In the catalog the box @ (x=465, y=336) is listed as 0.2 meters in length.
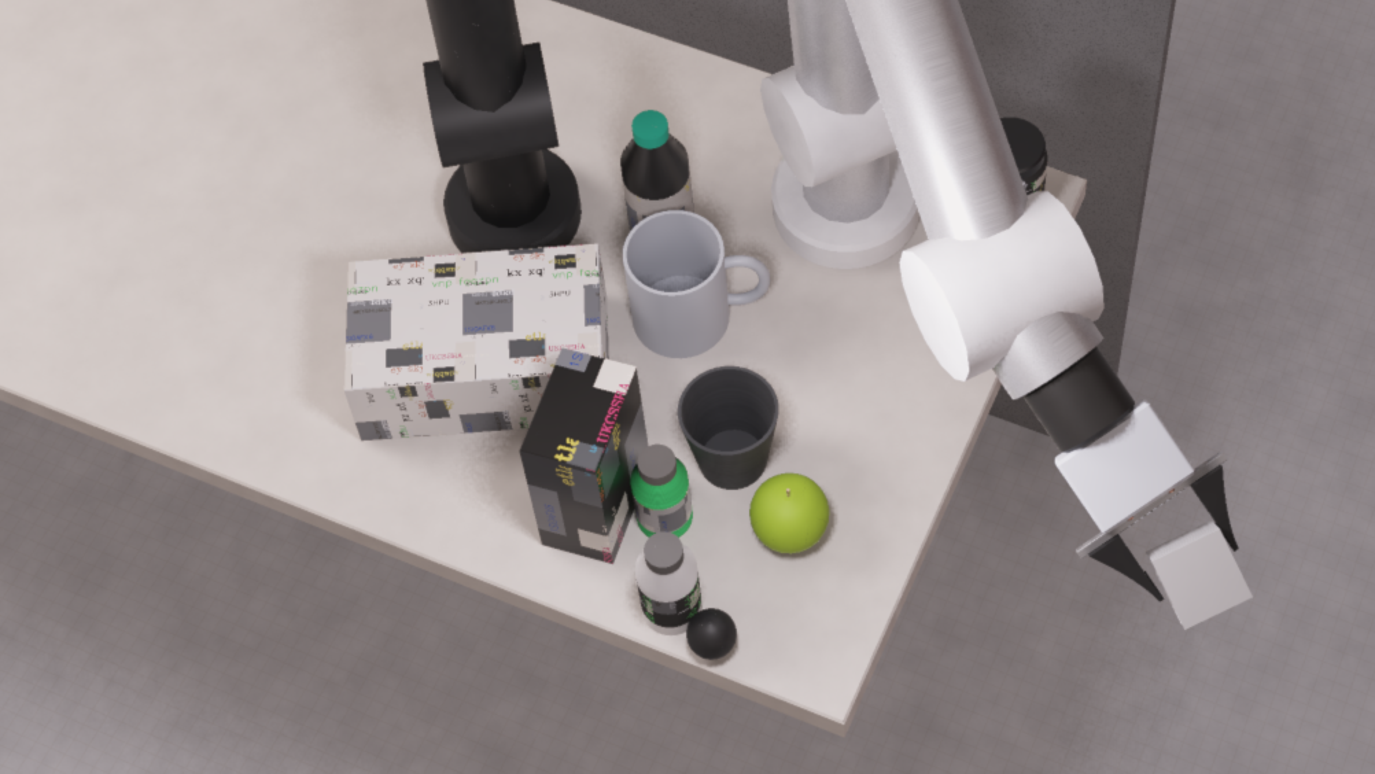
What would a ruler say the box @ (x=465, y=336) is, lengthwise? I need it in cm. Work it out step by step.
Real size = 20.0 cm (given)
No estimate is needed, so the answer is 20.0 cm.
